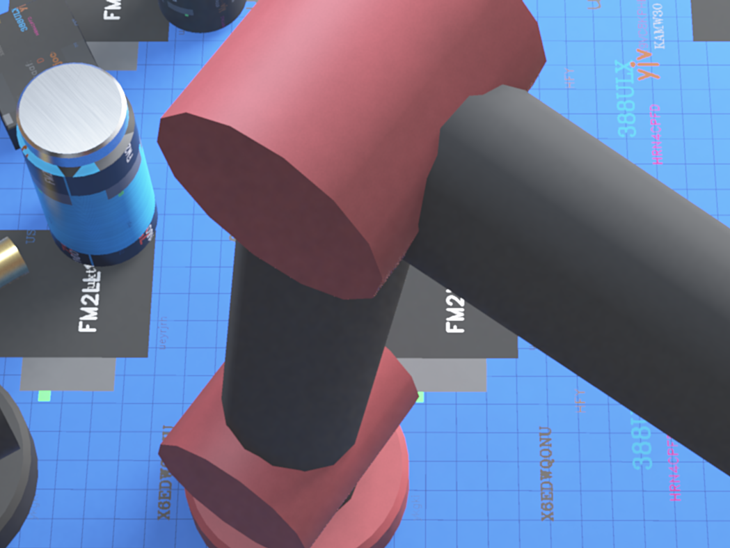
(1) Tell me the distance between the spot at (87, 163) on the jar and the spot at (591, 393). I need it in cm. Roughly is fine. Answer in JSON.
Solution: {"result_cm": 35}
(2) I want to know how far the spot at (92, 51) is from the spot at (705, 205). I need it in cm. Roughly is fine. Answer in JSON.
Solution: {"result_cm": 43}
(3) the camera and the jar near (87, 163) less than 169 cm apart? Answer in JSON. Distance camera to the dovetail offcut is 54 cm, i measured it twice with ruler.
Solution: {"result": true}
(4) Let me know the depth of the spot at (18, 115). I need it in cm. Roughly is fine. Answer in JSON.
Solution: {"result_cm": 125}
